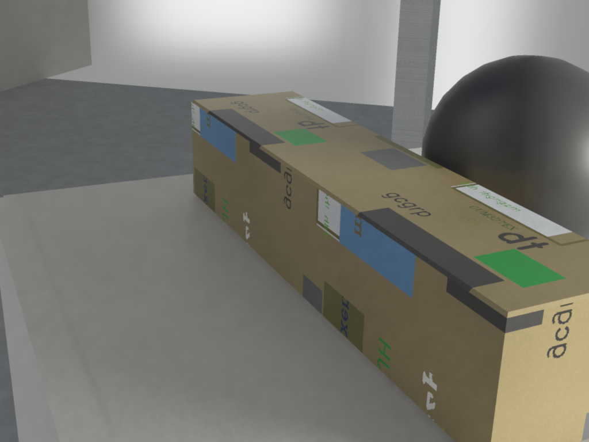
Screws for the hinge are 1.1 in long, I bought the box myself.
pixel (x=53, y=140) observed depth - 165 in
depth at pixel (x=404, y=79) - 139 in
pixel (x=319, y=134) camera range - 11 in
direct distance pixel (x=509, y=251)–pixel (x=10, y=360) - 9 in
